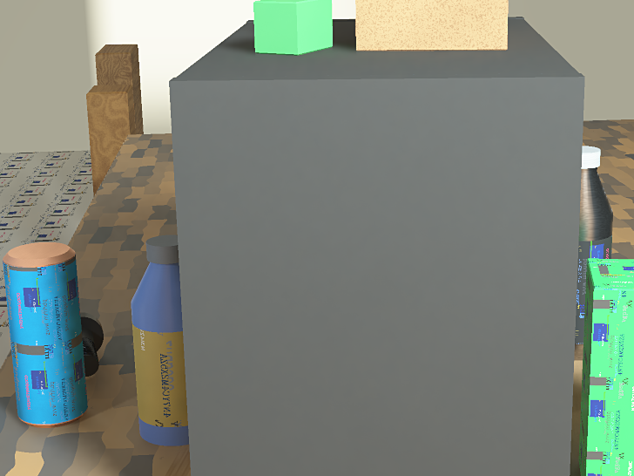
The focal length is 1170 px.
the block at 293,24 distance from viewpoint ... 73 cm
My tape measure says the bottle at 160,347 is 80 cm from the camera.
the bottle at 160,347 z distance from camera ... 80 cm
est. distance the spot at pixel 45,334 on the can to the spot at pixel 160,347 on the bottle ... 9.1 cm
